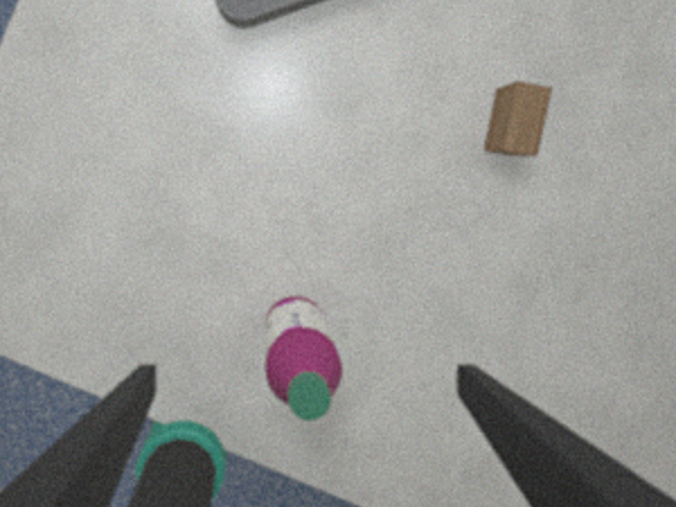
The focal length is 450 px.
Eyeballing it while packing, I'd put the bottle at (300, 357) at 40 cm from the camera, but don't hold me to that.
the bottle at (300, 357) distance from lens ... 35 cm
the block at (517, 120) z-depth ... 43 cm
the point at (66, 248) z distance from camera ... 42 cm
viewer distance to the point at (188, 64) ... 41 cm
